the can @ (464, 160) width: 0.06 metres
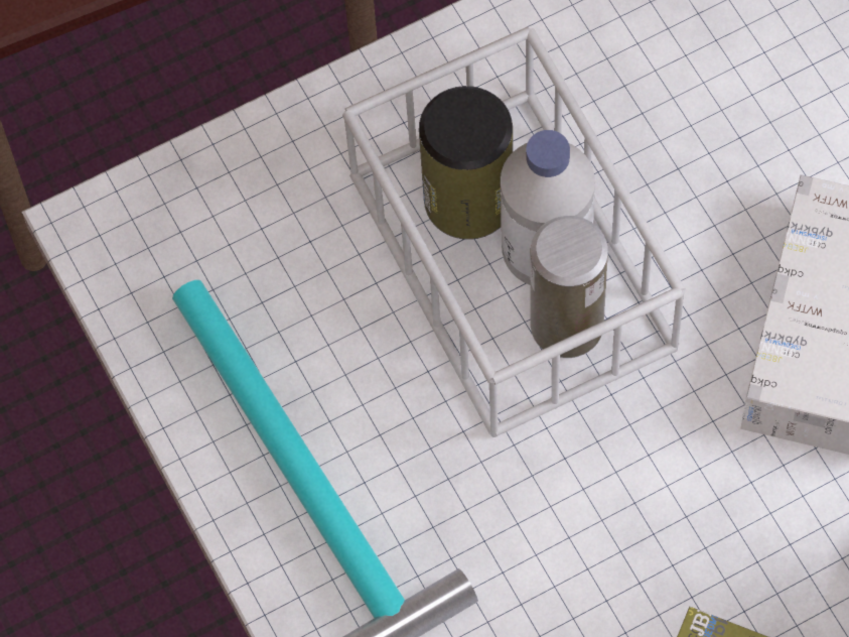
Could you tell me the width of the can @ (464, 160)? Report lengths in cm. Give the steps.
Physical size = 6.0 cm (given)
No estimate is needed, so the answer is 6.0 cm.
